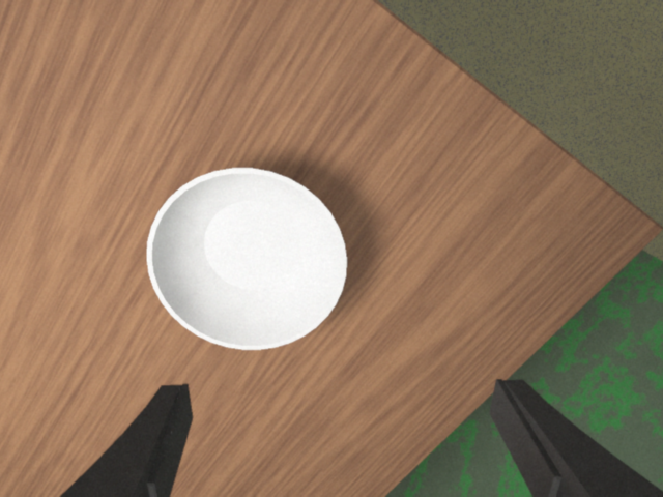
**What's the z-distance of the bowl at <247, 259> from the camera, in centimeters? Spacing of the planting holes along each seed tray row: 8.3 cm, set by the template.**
~32.7 cm

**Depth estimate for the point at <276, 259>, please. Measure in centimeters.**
~32.8 cm

